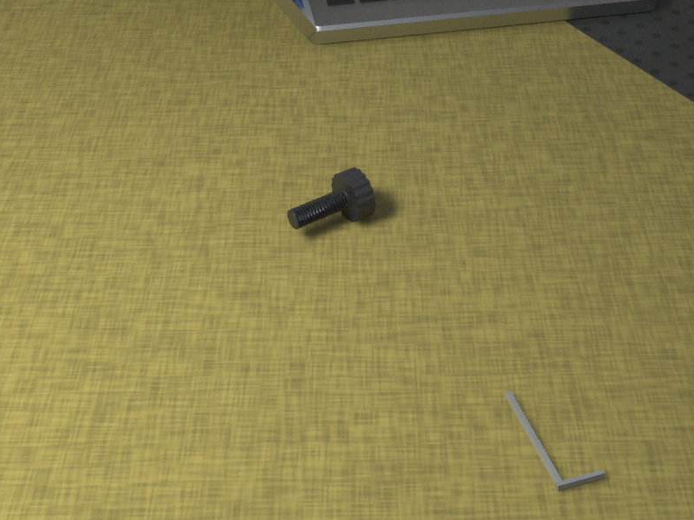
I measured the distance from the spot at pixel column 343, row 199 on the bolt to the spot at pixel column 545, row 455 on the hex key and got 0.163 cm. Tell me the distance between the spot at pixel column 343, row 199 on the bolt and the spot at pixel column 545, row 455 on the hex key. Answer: About 0.163 meters, going by the photo. Is 0.163 cm a typo?
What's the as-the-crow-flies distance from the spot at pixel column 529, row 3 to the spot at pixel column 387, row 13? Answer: 0.083 meters.
